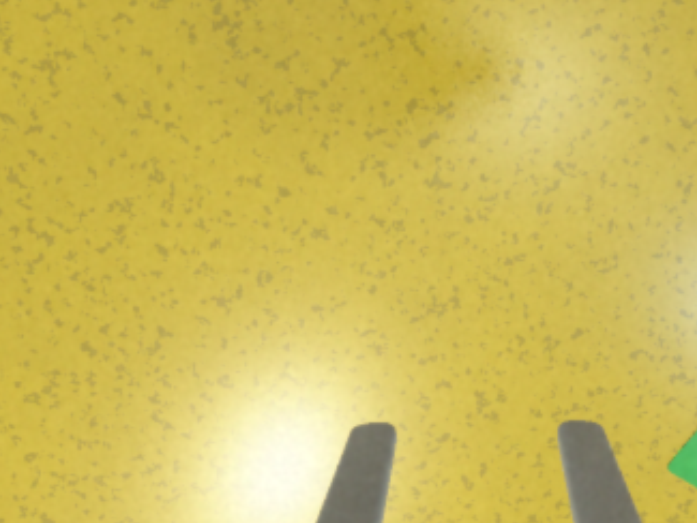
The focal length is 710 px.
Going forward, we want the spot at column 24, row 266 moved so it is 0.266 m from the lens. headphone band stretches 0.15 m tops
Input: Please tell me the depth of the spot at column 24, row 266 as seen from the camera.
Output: 0.321 m
